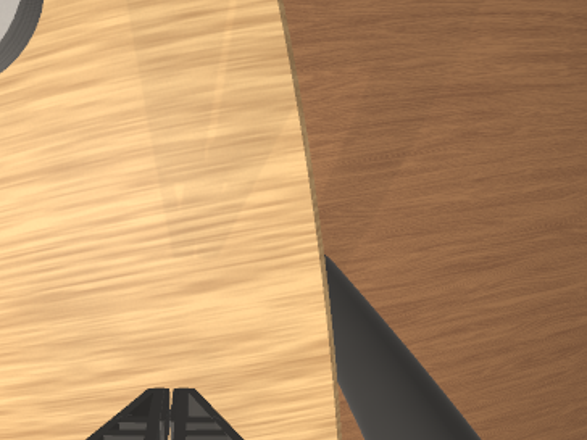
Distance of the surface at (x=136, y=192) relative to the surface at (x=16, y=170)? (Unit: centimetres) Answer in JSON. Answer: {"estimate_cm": 3.8}
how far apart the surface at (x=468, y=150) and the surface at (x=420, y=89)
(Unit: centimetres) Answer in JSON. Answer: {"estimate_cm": 14.7}
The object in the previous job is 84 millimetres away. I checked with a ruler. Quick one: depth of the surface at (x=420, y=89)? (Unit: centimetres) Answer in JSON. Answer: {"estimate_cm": 92.2}
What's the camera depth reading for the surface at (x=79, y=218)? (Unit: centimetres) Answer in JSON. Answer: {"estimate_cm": 14.8}
